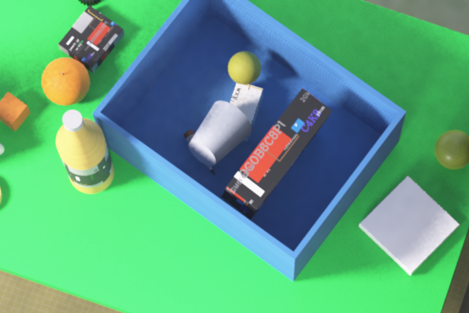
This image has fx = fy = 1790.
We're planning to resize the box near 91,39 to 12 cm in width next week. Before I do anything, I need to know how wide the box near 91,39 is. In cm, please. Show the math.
Distance from the camera ≈ 302.8 cm
Endpoints: (73, 24), (109, 53)
Size in pixels = √((109 − 73)² + (53 − 24)²) = 46 px
Physical size = distance from the camera × size in pixels ÷ focal length = 302.8 × 46 ÷ 1790 = 7.8 cm
